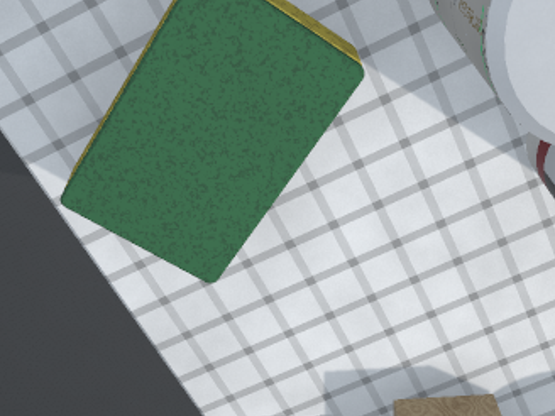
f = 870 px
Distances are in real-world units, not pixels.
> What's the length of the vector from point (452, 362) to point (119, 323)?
About 105.2 centimeters.
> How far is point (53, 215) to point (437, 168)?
About 102.8 centimeters.
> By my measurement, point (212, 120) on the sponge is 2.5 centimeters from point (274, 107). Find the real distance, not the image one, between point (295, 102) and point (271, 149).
About 2.2 centimeters.
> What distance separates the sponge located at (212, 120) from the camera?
About 34.2 centimeters.
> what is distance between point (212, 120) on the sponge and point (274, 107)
2.5 centimeters.
